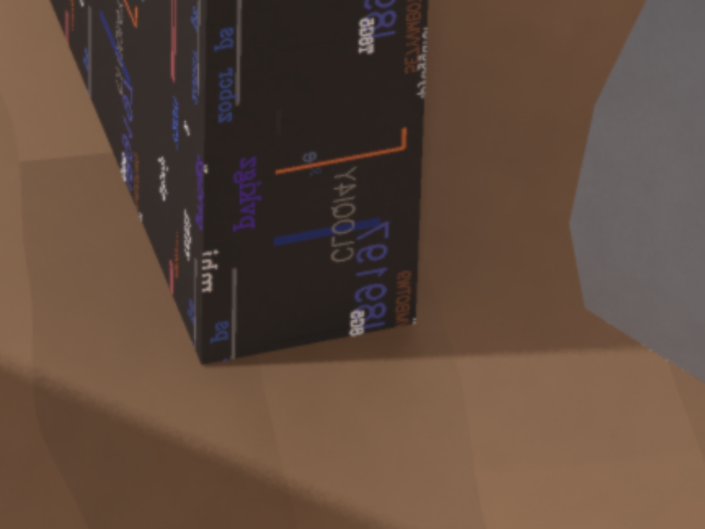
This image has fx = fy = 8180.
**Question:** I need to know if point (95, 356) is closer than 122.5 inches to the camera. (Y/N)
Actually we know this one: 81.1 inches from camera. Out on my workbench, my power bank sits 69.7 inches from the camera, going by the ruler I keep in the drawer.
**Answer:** Y

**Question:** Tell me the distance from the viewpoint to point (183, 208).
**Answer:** 80.4 inches

